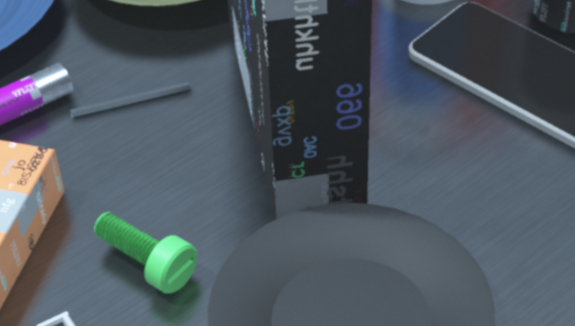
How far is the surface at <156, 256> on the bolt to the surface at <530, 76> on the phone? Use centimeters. 28.5
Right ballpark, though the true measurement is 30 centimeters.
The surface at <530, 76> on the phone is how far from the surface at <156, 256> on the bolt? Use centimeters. 30
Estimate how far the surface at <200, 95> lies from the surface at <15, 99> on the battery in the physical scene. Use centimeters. 12.4
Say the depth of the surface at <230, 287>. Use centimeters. 71.2
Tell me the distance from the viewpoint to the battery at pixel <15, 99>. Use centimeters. 82.6
